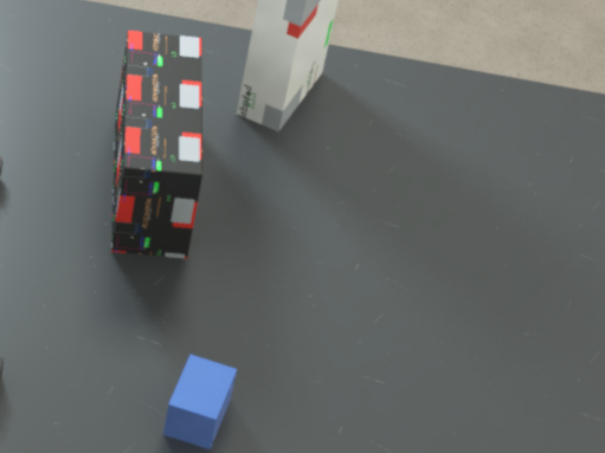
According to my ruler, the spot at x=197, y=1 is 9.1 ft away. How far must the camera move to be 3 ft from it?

Going by the figure you gave, it's 6.1 ft.

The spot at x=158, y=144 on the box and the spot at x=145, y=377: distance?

I get 0.5 ft.

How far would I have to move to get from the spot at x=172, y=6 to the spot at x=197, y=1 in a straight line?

0.1 ft

